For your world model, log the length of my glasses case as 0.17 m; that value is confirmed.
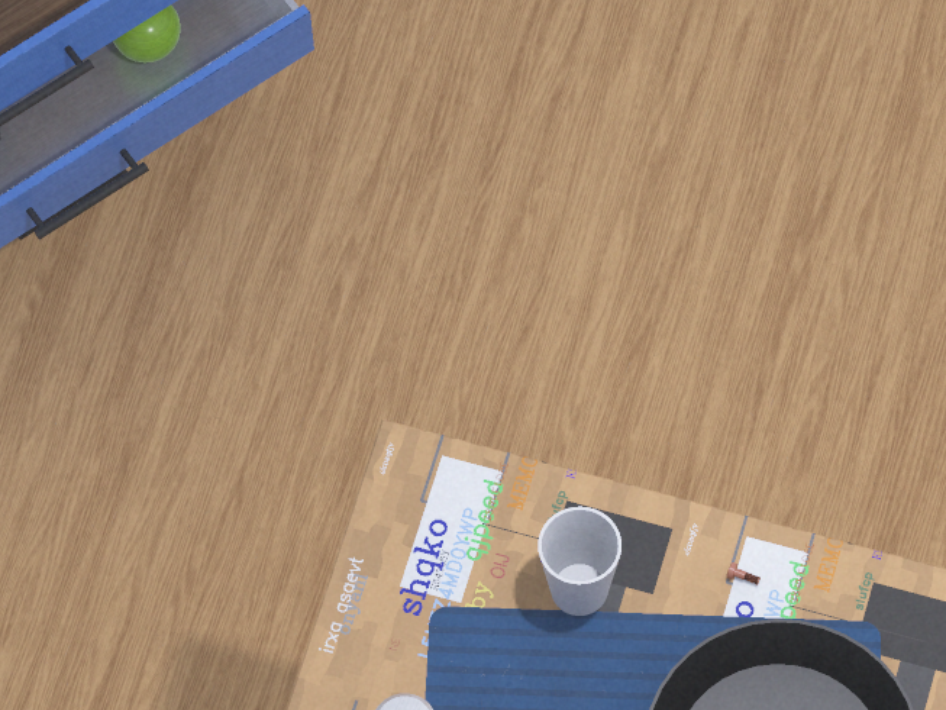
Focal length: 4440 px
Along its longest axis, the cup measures 0.1 m.
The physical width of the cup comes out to 0.07 m.
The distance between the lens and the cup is 3.93 m.
